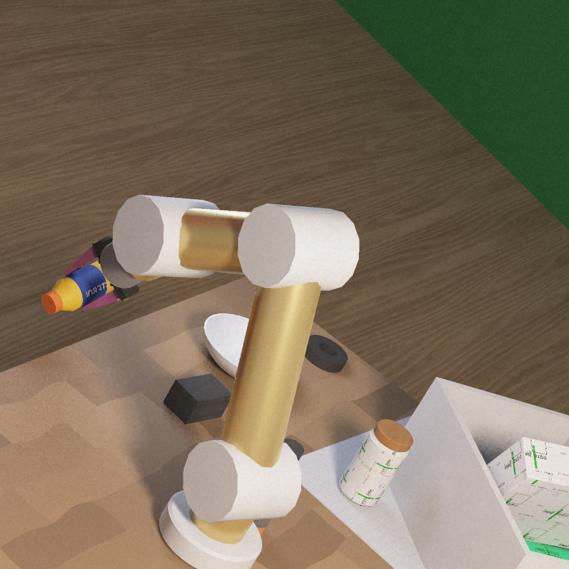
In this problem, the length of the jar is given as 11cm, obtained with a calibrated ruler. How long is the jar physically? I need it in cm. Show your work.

True span = 11.0 cm (from the question)
Answer: 11.0 cm
